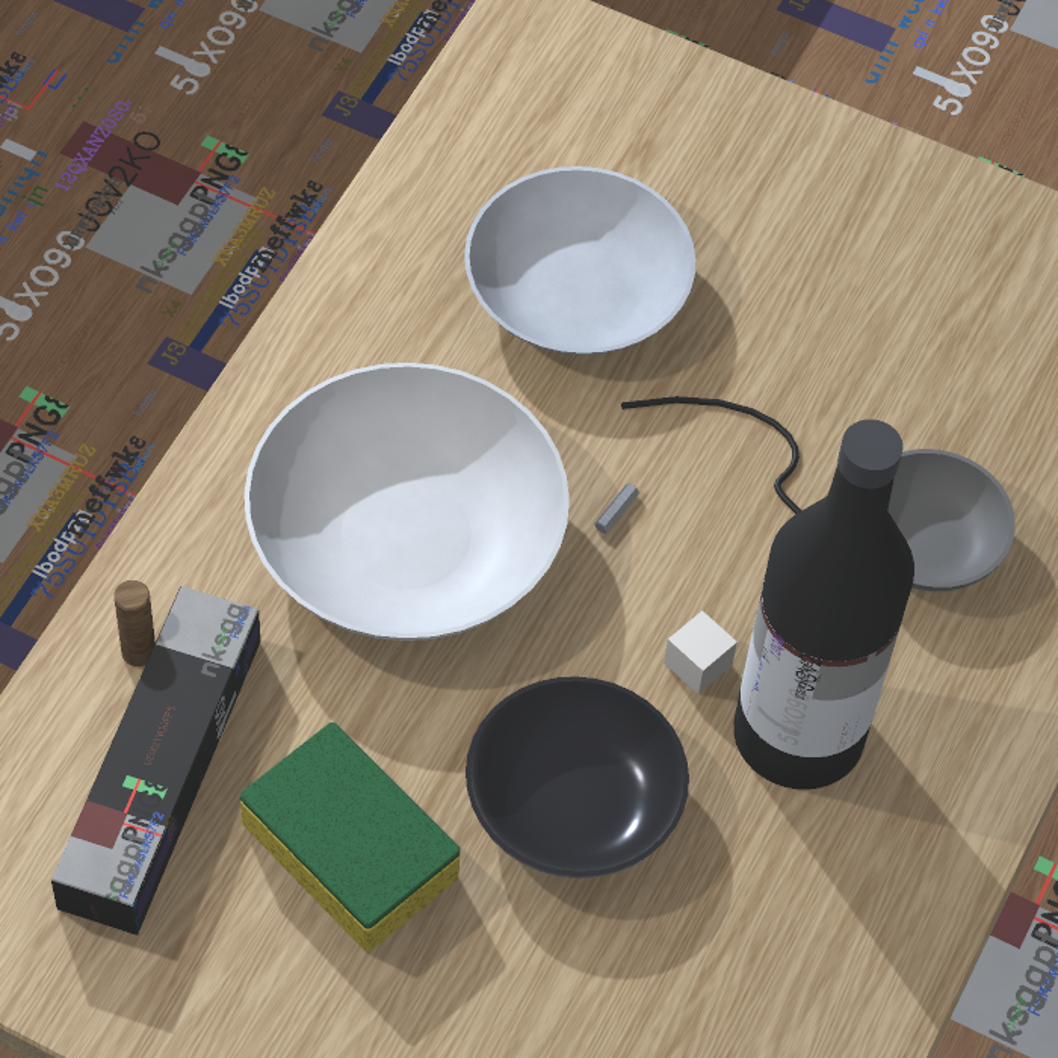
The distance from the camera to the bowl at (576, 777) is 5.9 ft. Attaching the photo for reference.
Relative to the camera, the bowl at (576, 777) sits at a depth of 5.9 ft.
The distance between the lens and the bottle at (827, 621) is 5.4 ft.
